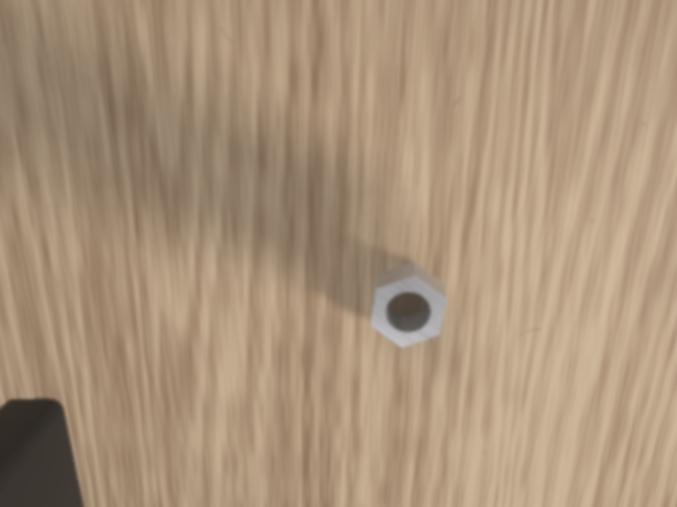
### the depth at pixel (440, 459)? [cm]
14.6 cm

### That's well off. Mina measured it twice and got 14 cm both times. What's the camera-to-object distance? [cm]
14 cm

